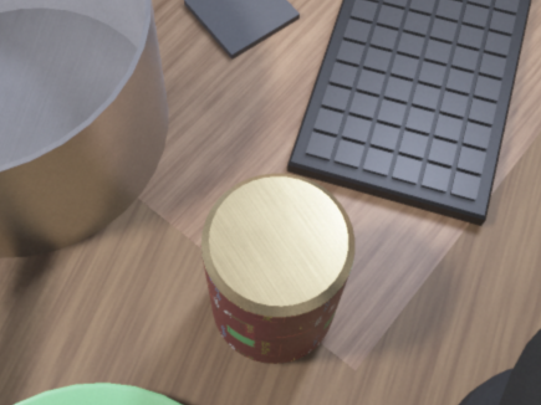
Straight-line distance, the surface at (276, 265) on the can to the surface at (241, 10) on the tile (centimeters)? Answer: Approximately 25.4 centimetres
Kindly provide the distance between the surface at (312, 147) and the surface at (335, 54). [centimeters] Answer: Approximately 7.7 centimetres
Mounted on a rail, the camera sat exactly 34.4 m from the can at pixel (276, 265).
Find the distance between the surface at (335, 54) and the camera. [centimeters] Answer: Approximately 51.1 centimetres
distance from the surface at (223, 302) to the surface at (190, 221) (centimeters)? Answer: Approximately 12.5 centimetres
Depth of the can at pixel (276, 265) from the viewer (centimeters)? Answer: About 34.4 centimetres, going by the photo. Is 34.4 m a typo?
